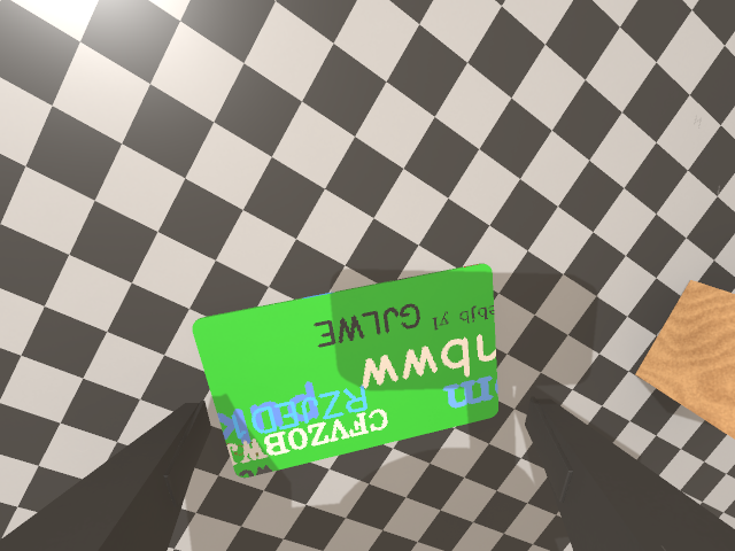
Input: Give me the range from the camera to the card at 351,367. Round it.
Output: 12 centimeters
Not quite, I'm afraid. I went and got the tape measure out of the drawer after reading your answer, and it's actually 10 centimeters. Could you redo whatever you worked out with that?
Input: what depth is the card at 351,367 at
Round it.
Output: 10 centimeters
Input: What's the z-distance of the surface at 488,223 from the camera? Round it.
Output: 10 centimeters
